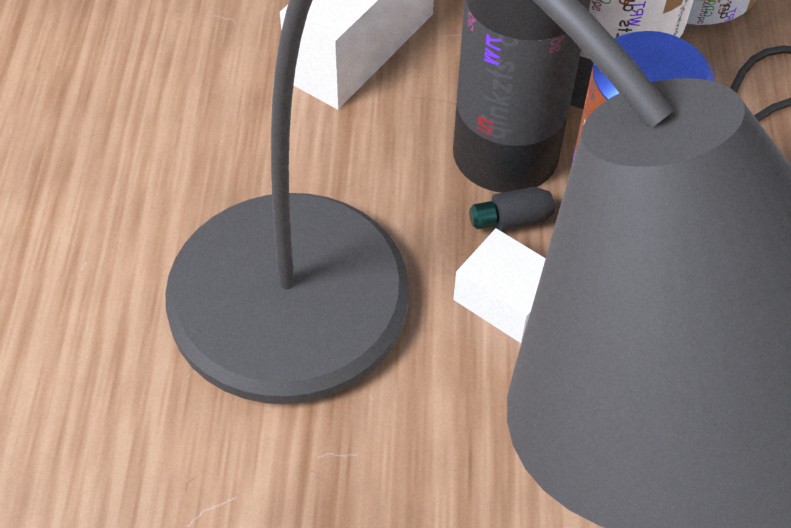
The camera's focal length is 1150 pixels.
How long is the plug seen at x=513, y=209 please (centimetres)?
about 4.6 centimeters
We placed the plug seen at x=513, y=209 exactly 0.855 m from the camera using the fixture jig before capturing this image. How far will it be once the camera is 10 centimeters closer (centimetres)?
75.5 centimeters
